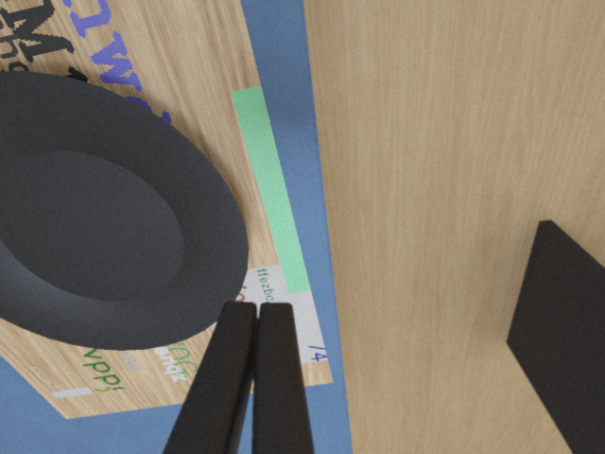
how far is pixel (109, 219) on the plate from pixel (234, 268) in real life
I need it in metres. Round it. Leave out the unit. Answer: 0.09
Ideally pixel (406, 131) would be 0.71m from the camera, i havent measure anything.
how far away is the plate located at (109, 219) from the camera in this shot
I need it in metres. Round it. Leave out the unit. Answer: 0.24
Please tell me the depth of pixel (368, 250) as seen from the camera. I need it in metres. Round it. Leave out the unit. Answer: 1.4
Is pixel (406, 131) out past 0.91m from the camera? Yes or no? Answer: Yes
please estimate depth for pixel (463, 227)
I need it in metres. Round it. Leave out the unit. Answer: 1.35
